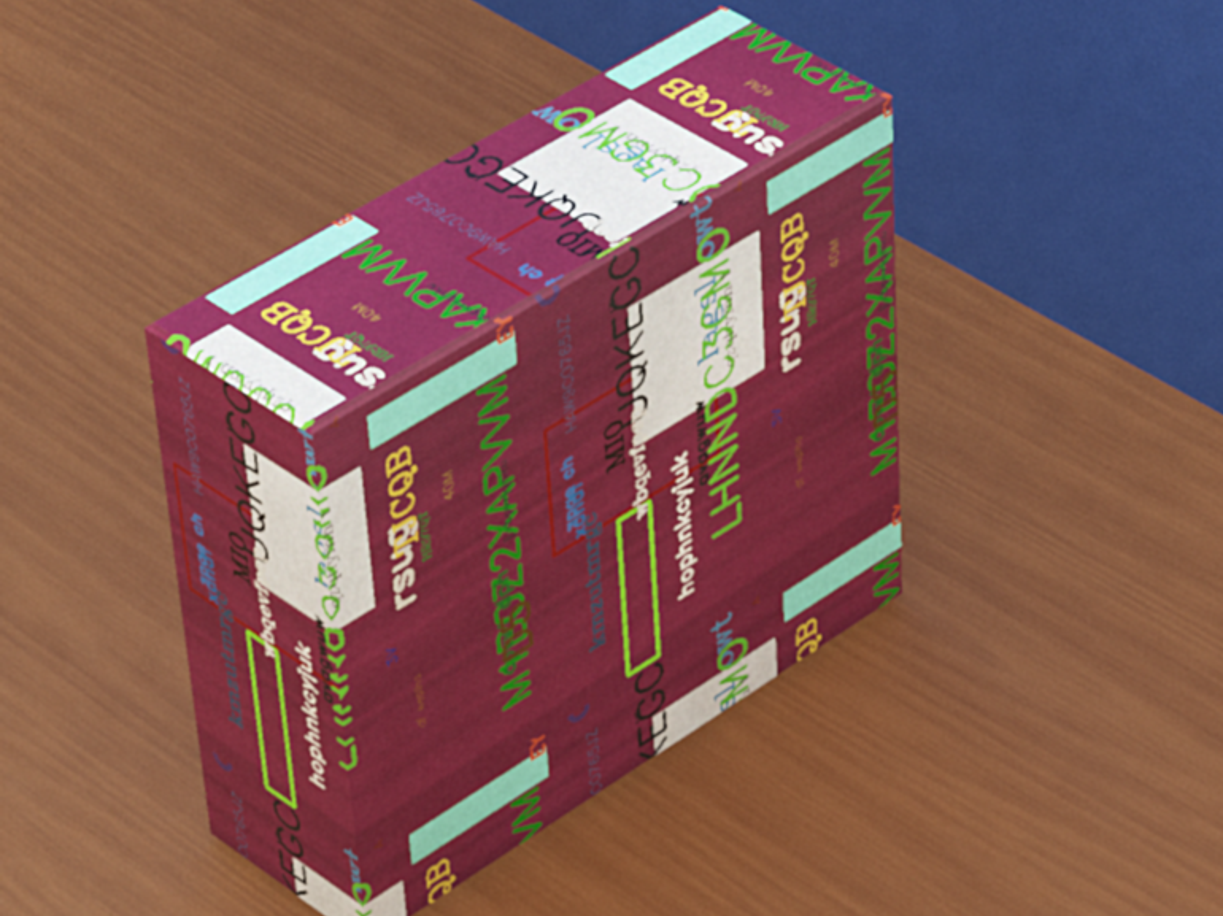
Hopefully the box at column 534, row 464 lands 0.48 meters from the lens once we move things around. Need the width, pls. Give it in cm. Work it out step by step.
Distance ≈ 61.8 cm
Edges: (190, 672), (895, 279)
Size in the image = √((895 - 190)² + (672 - 279)²) = 807 px
Focal length ≈ 5230 px
Real size = distance × size in the image / focal length = 61.8 × 807 / 5230 = 9.5 cm
